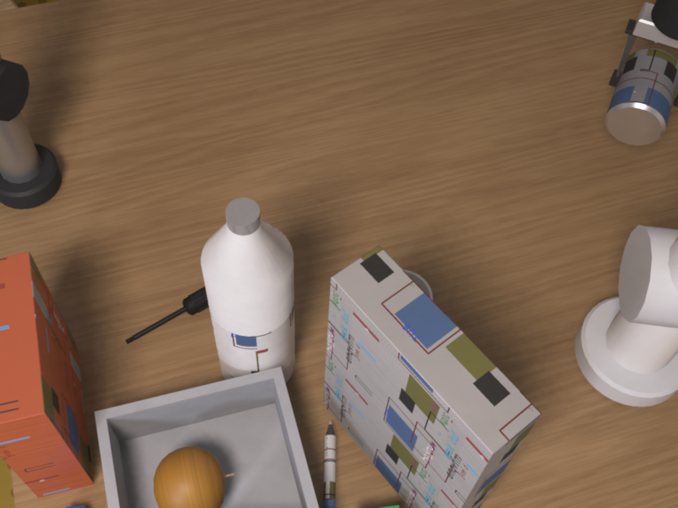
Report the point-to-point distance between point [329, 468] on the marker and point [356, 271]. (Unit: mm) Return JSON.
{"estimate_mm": 292}

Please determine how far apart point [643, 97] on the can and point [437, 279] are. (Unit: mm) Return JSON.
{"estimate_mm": 338}

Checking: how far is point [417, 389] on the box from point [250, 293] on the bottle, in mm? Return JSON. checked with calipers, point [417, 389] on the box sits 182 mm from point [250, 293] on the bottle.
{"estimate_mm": 182}

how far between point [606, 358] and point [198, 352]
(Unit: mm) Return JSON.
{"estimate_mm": 480}

